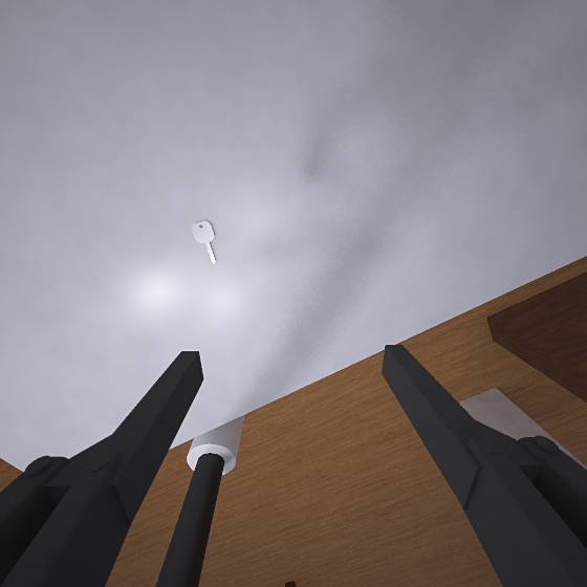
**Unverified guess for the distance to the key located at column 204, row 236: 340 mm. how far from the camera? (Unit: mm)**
295

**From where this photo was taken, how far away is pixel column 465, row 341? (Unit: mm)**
1240

